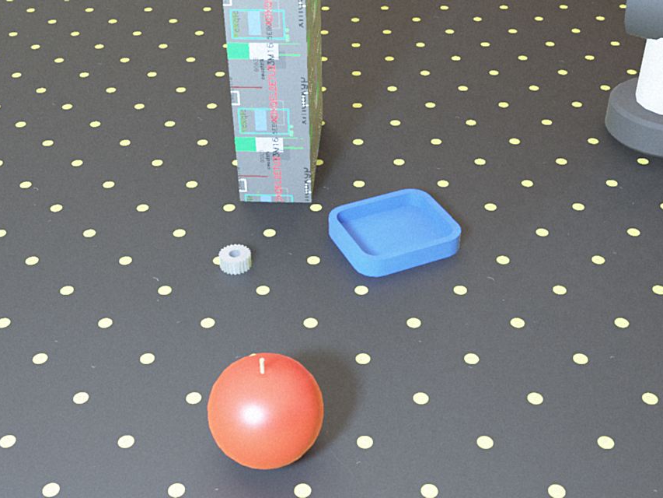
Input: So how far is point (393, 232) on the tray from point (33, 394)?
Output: From point (393, 232) on the tray to point (33, 394) it is 0.322 meters.
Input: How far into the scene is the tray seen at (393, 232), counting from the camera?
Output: Measured from the camera, the tray seen at (393, 232) is 0.774 meters away.
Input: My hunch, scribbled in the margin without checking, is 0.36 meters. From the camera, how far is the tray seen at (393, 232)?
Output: The camera is separated from the tray seen at (393, 232) by 0.774 meters.
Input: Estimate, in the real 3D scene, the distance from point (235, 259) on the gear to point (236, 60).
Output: The direct distance between point (235, 259) on the gear and point (236, 60) works out to 0.164 meters.
